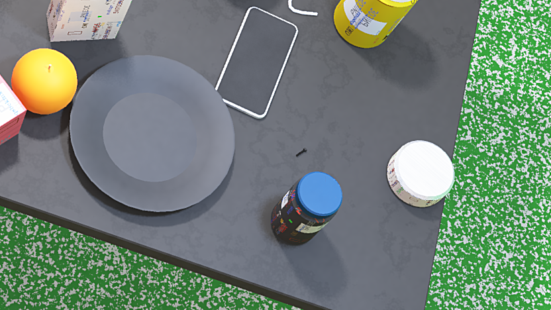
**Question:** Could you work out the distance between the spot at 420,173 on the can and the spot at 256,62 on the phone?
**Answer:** Measured in 3D, the distance from the spot at 420,173 on the can to the spot at 256,62 on the phone is 0.26 meters.

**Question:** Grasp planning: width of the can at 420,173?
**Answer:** Edge to edge, the can at 420,173 spans 0.08 meters.

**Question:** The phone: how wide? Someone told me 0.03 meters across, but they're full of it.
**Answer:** Width-wise, the phone comes in at 0.07 meters.

